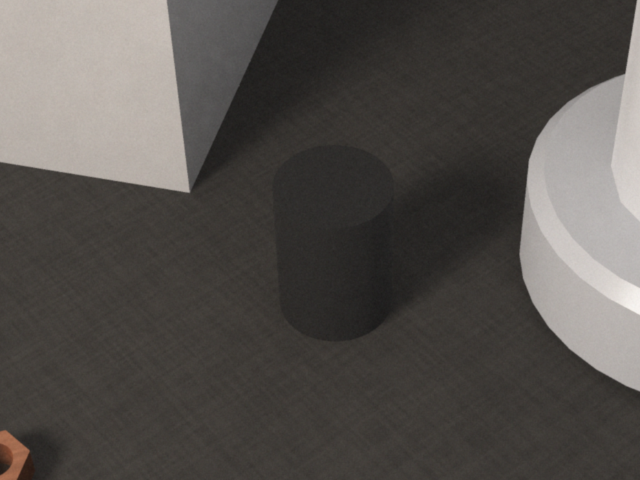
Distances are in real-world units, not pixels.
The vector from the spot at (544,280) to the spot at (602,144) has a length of 41 millimeters.
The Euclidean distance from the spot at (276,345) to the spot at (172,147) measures 69 millimeters.
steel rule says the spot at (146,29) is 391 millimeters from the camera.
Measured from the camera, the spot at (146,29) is 391 millimeters away.
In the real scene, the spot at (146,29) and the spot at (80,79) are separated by 30 millimeters, point to point.
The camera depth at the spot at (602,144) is 390 millimeters.
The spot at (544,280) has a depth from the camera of 380 millimeters.
